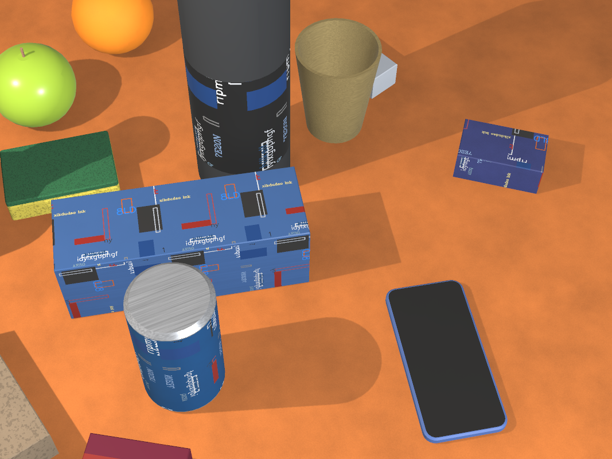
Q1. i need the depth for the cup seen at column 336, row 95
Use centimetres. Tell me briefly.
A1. Roughly 86 cm.

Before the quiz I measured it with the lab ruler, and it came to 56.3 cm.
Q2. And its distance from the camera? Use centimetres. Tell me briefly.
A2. That's 56.3 cm.

